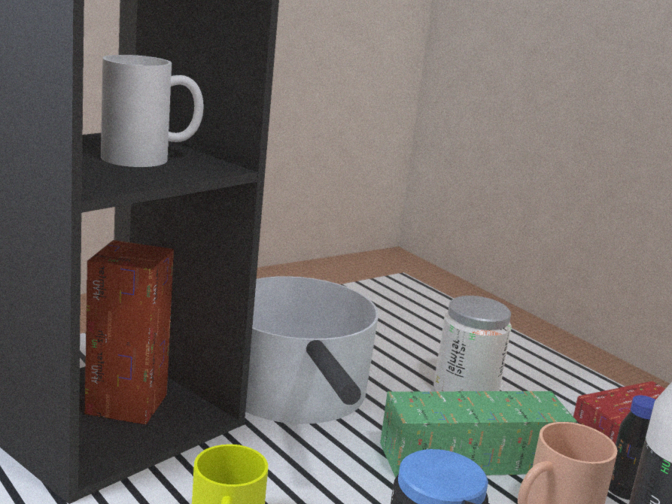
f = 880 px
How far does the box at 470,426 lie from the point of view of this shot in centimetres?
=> 98.1 cm
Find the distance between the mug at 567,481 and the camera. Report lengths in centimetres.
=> 89.3 cm
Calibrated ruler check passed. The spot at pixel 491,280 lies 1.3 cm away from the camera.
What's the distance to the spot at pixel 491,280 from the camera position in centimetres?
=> That 1.3 cm doesn't fit this picture. I'd estimate 414.2 cm.
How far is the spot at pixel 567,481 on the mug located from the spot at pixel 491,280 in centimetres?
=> 328.9 cm
